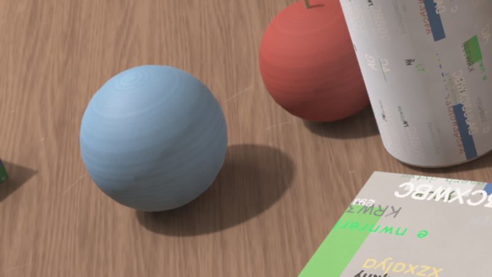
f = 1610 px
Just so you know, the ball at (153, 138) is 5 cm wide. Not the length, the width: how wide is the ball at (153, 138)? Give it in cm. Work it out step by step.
True size ≈ 5.0 cm (given)
No estimate is needed, so the answer is 5.0 cm.
